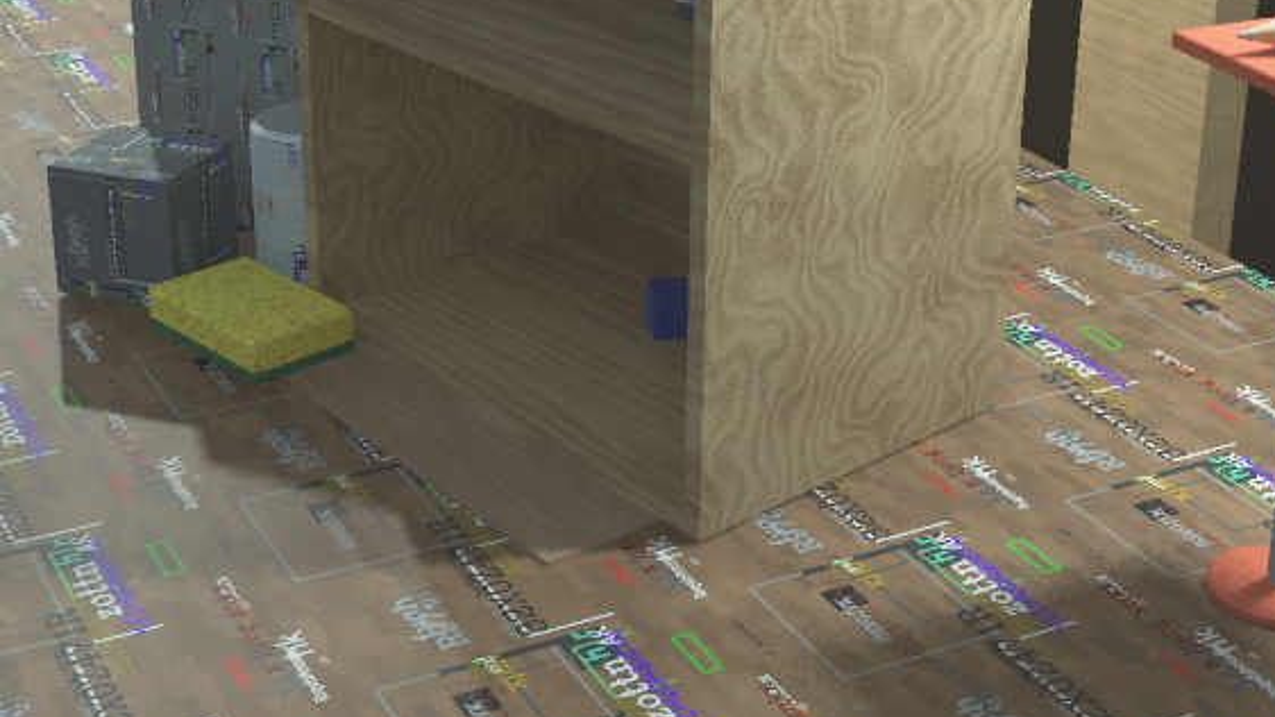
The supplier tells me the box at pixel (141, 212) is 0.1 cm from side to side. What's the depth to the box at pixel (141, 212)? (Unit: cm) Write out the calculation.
0.1 cm can't be right, so I'll go by the picture.
Physical size ≈ 11.0 cm
Endpoints: (52, 220), (233, 209)
Size in the image = √((233 − 52)² + (220 − 209)²) = 181 px
Focal length ≈ 2270 px
Depth = focal length × physical size / size in the image = 2270 × 11.0 / 181 = 138.0 cm
